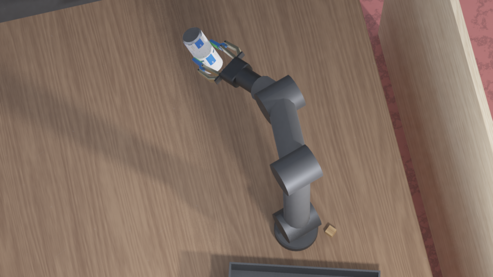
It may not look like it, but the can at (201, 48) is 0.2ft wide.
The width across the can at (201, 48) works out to 0.2ft.
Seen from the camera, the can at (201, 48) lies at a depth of 19.6ft.
